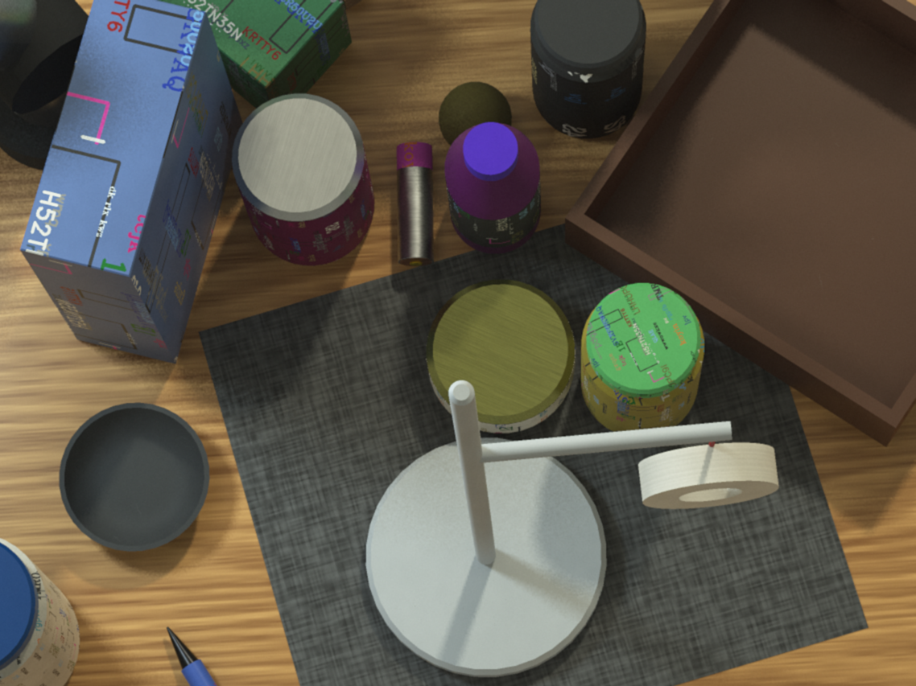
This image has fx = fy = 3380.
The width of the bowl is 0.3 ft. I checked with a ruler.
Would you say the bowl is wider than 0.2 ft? yep
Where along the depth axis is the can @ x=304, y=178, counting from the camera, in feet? ~6.5 ft
